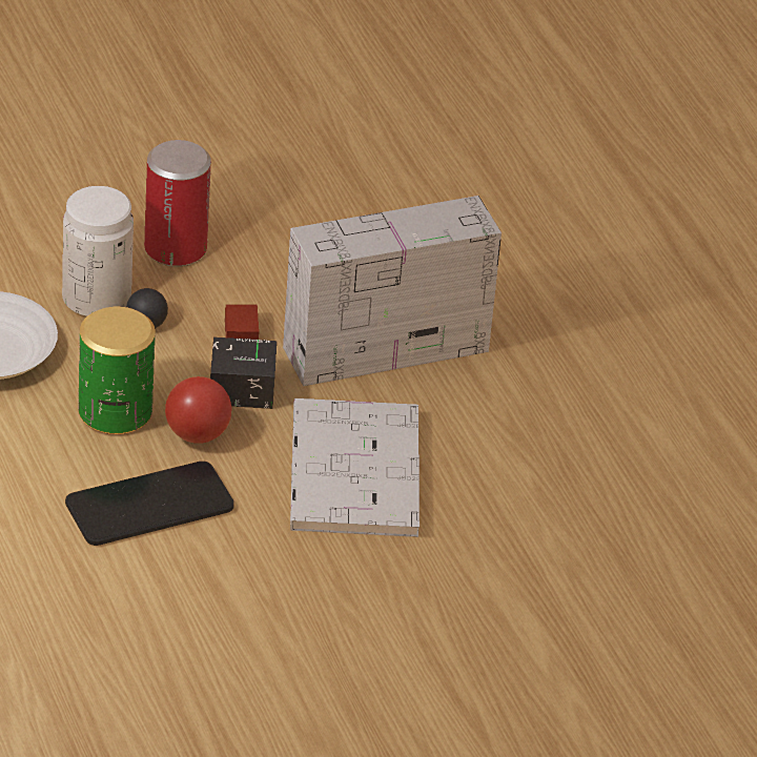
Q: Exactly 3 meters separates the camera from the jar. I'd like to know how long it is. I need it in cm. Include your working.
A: Distance = 300.0 cm (given)
Endpoints: (96, 309), (99, 186)
Span in the image = sqrt((99 - 96)^2 + (309 - 186)^2) = 123 px
Focal length ≈ 3880 px
Real span = distance * span in the image / focal length = 300.0 * 123 / 3880 = 9.5 cm
